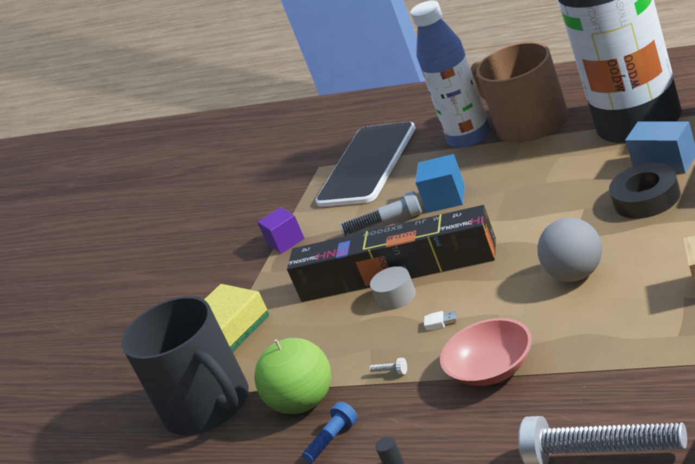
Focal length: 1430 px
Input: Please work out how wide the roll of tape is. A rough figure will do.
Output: roughly 6 cm
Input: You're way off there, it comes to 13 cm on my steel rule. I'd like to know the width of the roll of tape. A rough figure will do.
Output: 13 cm wide.
